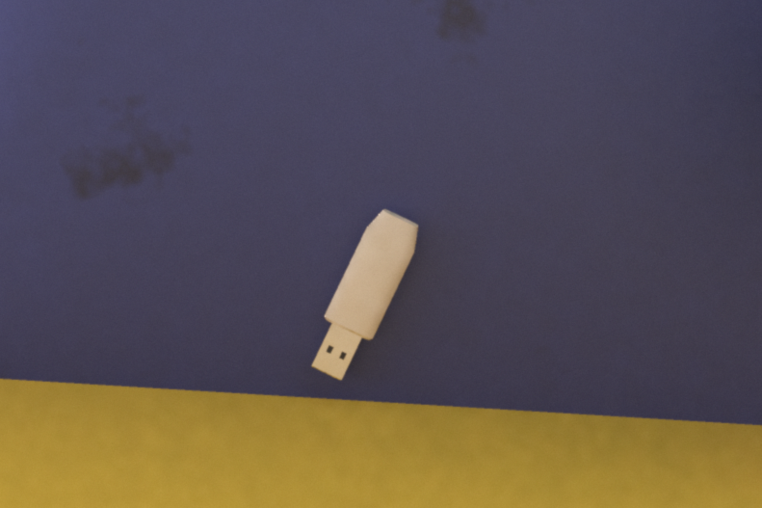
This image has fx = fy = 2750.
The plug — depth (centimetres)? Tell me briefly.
The camera depth at the plug is 66.5 centimeters.

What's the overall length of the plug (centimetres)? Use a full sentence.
The true length of the plug, not its pixel size, is 4.2 centimeters.

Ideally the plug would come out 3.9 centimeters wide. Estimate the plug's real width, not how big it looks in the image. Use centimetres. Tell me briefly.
The width across the plug works out to 1.3 centimeters.

